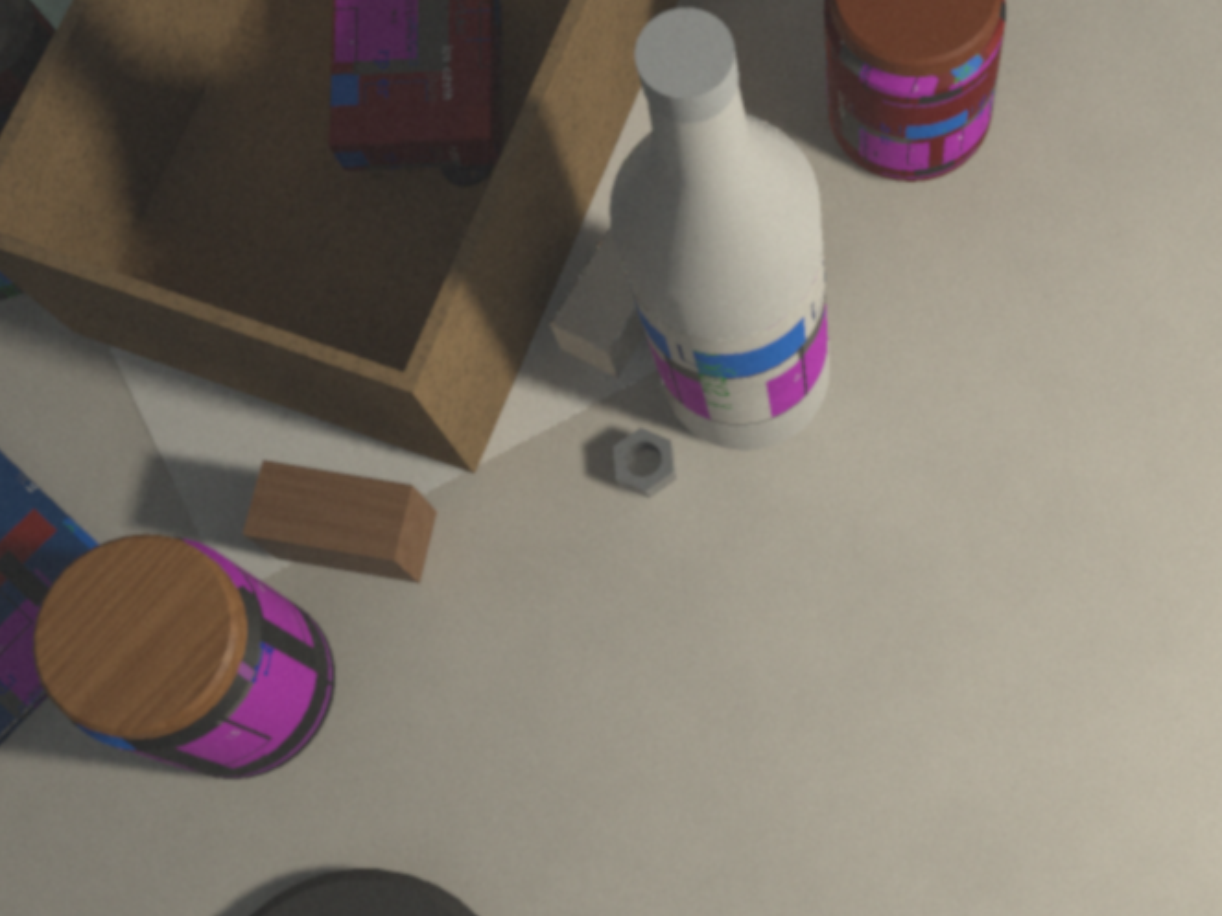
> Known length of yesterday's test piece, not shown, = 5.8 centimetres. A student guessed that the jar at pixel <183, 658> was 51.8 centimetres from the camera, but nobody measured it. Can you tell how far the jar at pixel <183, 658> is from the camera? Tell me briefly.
Measured from the camera, the jar at pixel <183, 658> is 68.5 centimetres away.
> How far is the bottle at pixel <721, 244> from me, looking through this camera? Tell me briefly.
The distance from the camera to the bottle at pixel <721, 244> is 63.8 centimetres.
